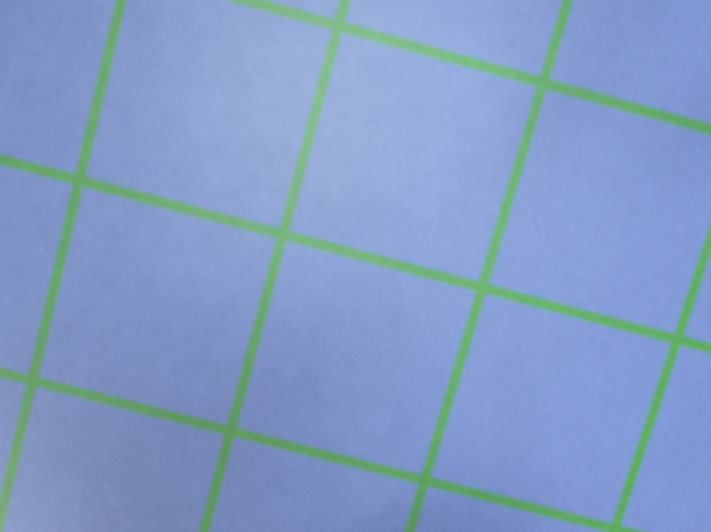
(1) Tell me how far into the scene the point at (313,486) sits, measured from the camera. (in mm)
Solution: 255 millimeters.
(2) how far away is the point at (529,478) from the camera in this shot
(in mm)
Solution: 262 millimeters.
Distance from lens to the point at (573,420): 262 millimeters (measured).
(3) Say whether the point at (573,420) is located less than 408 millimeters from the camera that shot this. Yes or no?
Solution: Yes.
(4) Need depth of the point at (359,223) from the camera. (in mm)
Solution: 251 millimeters.
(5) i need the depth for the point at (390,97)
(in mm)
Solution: 250 millimeters.
